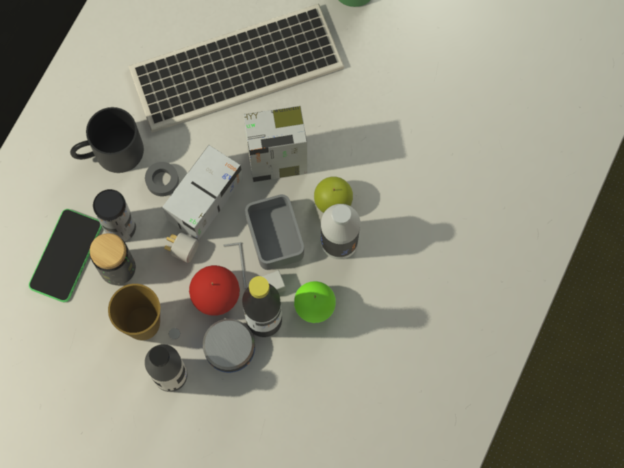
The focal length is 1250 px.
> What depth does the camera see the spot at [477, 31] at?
about 2.25 m
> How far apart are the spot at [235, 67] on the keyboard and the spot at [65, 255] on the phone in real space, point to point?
about 0.44 m
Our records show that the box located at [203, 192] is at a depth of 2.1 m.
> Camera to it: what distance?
2.1 m
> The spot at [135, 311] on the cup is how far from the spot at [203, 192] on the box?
about 0.23 m
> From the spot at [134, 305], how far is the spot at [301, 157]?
about 0.37 m
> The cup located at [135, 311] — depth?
about 2.11 m
